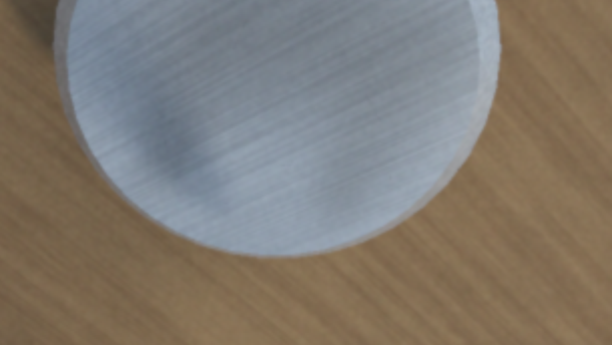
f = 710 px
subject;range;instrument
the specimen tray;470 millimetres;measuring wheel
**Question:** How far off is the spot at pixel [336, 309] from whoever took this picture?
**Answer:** Around 209 millimetres.

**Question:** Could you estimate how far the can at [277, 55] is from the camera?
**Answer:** Maybe 132 millimetres.

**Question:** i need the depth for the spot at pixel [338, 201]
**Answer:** The camera is 148 millimetres from the spot at pixel [338, 201].

